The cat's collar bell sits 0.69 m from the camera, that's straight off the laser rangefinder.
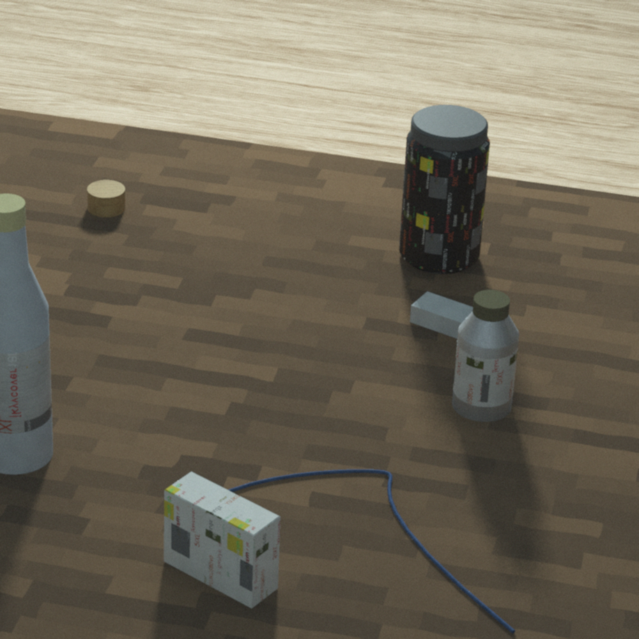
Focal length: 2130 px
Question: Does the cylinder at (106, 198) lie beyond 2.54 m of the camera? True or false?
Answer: False.

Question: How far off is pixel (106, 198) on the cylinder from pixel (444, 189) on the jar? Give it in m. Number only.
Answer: 0.34

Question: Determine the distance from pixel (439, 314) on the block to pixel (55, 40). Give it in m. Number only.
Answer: 2.56

